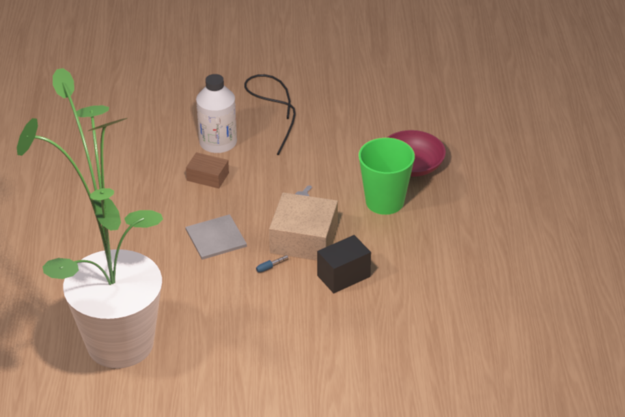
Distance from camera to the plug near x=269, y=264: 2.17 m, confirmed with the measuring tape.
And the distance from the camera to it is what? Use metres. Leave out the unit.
2.17
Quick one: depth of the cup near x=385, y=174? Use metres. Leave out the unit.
2.2
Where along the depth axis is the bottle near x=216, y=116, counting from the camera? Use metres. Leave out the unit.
2.33
